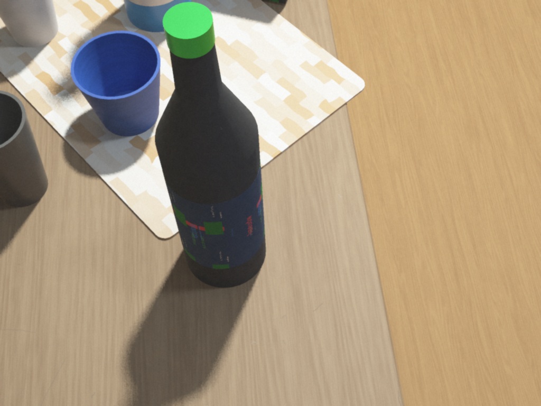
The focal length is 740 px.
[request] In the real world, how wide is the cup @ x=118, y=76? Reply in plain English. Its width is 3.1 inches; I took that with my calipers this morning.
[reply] Using the given value, 3.1 inches.
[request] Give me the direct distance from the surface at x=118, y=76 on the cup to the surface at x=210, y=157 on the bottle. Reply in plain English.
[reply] I get 12 inches.
